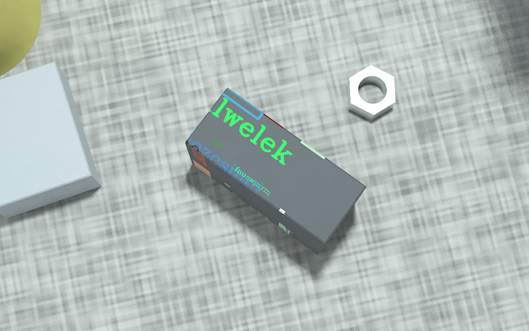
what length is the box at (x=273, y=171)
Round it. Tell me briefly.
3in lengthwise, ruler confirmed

The overall length of the box at (x=273, y=171) works out to 3in.

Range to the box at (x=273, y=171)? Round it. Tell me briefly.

Along the camera's viewing axis, the box at (x=273, y=171) is 16in out.

